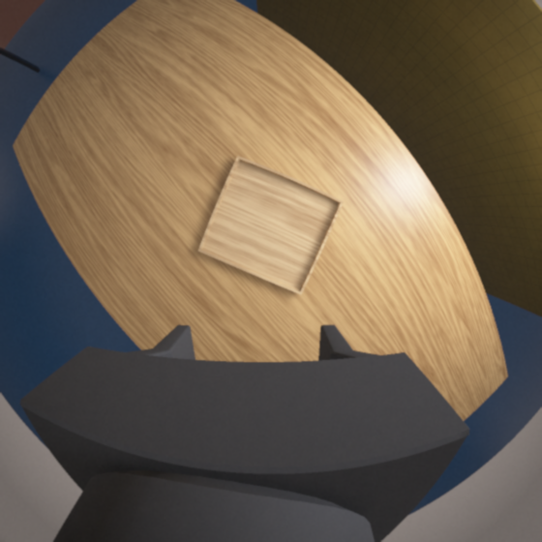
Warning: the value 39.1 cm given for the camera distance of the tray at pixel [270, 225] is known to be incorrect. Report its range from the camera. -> 36.7 cm
